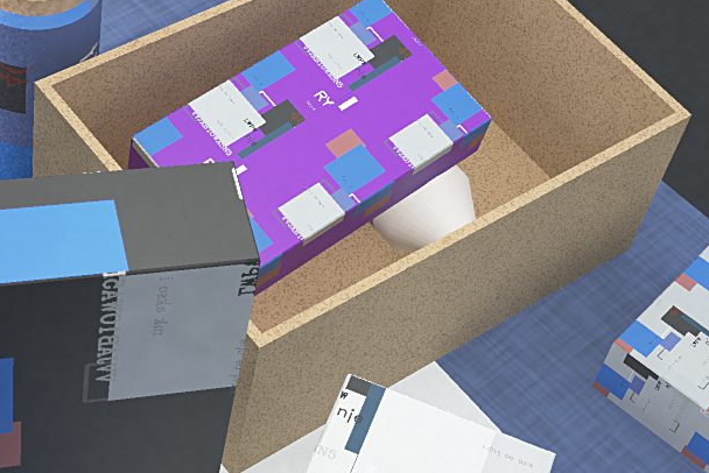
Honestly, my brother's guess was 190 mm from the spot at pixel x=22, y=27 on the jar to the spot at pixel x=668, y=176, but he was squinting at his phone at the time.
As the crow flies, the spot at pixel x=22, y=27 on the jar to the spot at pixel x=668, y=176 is 1207 mm.
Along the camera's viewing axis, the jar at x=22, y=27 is 895 mm out.
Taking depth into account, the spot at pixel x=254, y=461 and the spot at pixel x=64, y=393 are 258 mm apart.
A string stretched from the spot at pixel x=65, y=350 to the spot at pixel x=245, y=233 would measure 81 mm.
